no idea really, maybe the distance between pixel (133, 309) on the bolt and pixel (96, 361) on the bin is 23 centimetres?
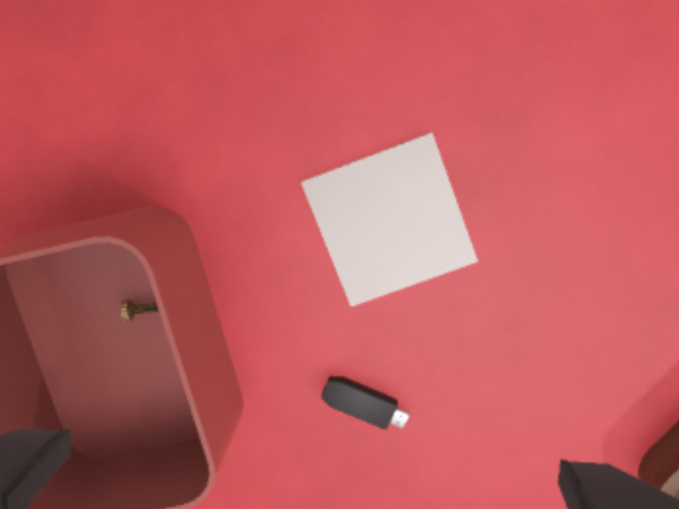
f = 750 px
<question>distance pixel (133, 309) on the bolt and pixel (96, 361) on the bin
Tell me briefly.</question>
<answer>Roughly 3.5 centimetres in a straight line.</answer>
